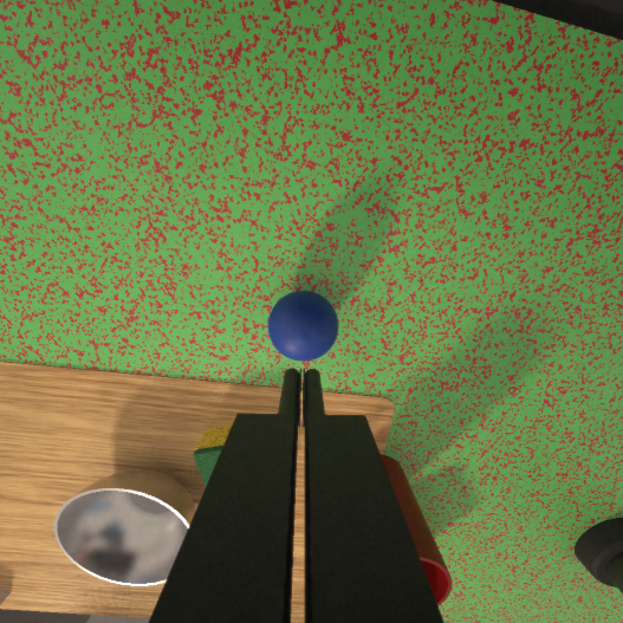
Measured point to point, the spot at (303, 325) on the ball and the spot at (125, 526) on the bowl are 13 in apart.
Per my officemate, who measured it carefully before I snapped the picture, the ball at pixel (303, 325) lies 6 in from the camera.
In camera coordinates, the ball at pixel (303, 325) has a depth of 6 in.
